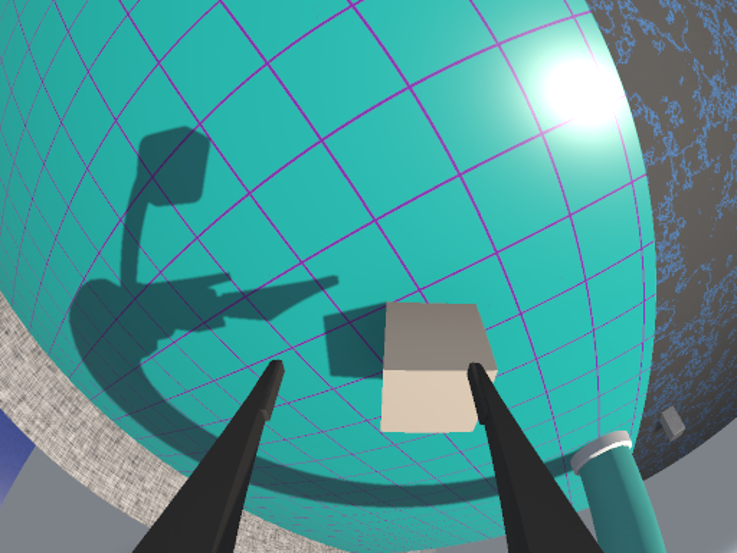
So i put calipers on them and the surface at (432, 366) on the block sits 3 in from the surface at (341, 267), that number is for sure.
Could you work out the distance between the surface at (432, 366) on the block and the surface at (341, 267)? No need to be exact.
3 in

